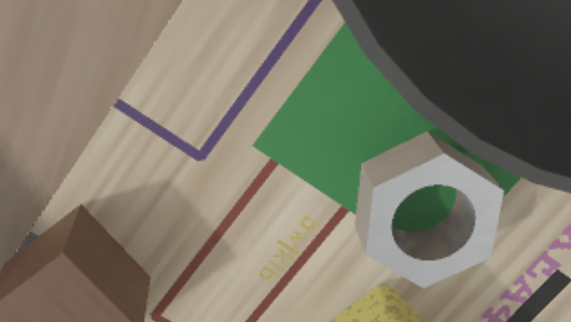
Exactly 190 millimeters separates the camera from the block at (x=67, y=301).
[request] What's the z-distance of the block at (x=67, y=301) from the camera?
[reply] 190 millimeters
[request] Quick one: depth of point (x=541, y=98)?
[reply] 182 millimeters
